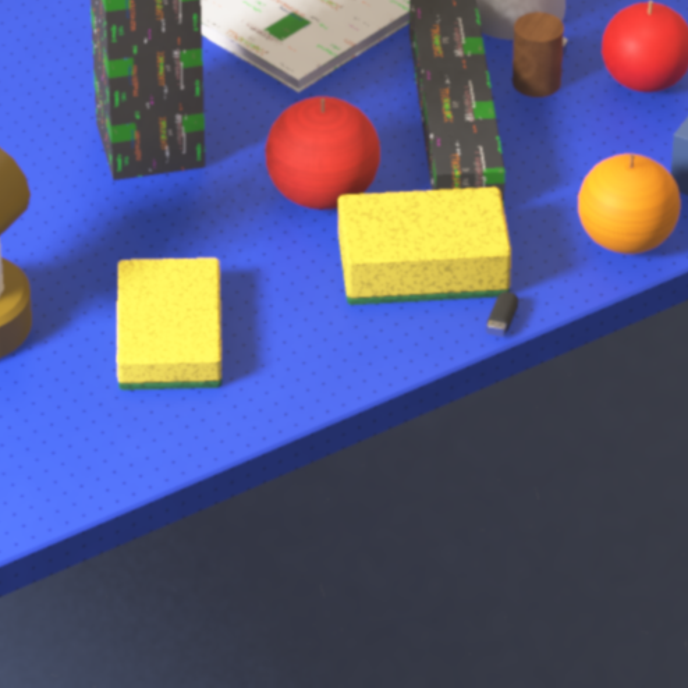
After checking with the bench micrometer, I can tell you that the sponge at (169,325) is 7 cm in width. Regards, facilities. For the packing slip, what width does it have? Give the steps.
Physical size ≈ 7.0 cm, as given
So the width is 7.0 cm.
